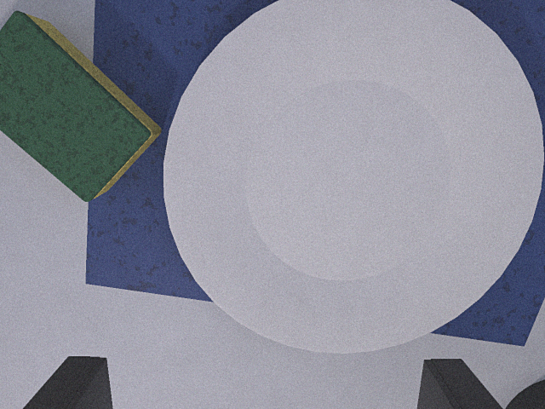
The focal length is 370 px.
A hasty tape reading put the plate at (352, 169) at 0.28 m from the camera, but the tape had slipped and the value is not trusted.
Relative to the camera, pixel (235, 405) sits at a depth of 0.306 m.
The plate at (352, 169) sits 0.248 m from the camera.
